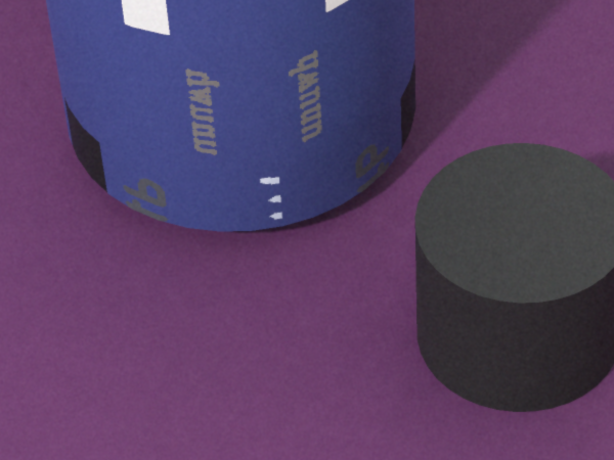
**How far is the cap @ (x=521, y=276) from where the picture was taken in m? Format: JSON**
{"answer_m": 0.416}

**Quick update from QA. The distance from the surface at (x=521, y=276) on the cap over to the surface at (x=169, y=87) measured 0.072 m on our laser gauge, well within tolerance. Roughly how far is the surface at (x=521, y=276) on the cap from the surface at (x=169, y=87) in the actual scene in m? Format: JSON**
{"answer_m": 0.072}

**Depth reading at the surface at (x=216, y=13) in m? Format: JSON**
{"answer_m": 0.417}

